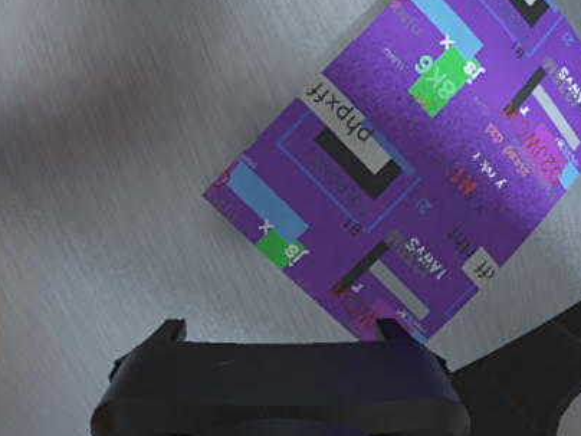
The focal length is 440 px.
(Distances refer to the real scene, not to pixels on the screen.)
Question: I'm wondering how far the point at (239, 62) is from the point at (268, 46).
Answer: Around 19 mm.

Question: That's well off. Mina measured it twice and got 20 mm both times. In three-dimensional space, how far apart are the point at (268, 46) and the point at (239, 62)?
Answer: 20 mm.

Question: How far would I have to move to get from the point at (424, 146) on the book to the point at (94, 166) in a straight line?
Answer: Around 207 mm.

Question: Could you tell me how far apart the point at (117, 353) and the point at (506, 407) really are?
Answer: Around 664 mm.

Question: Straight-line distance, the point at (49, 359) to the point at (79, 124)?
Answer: Around 178 mm.

